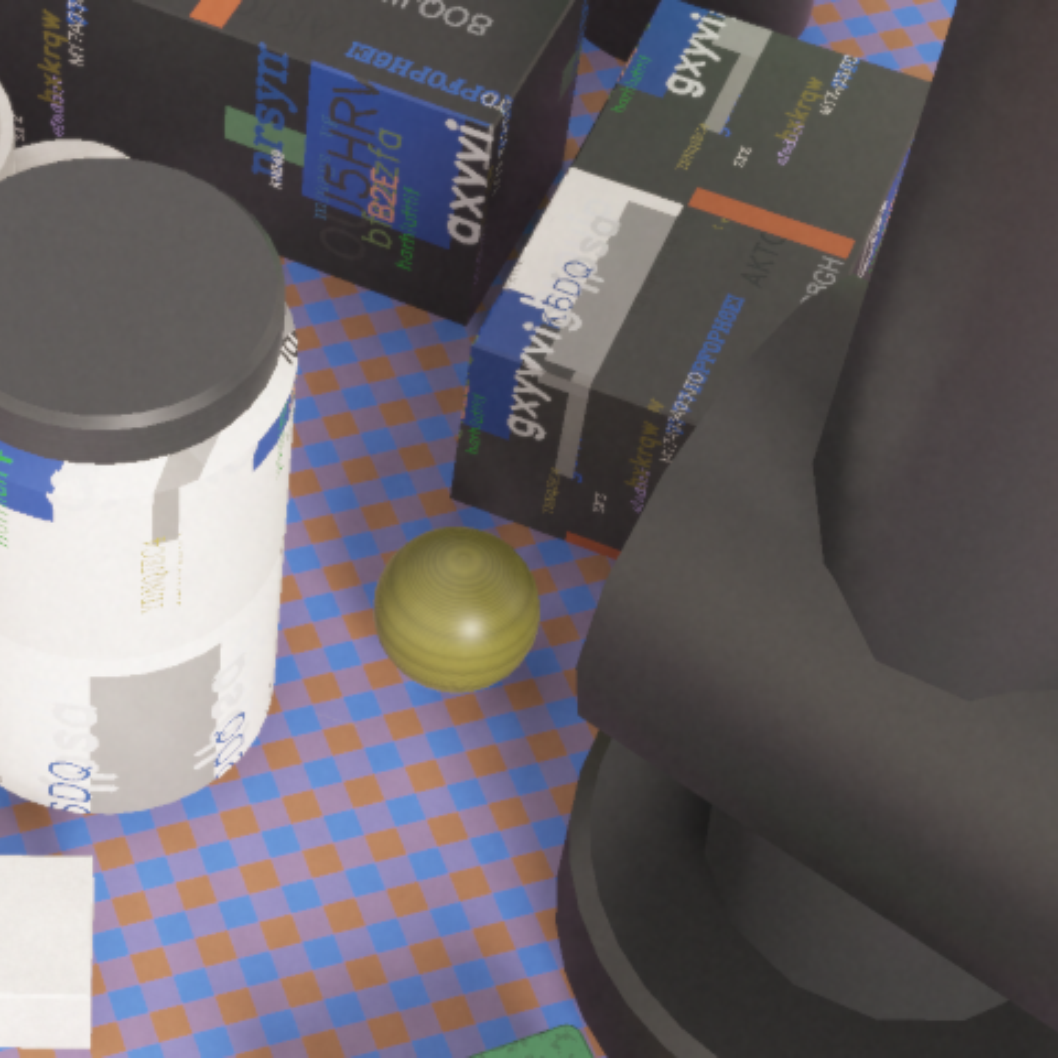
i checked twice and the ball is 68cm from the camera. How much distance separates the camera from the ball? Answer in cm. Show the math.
Distance from the camera = 68.0 cm (given)
There's nothing to calculate: the depth is 68.0 cm.
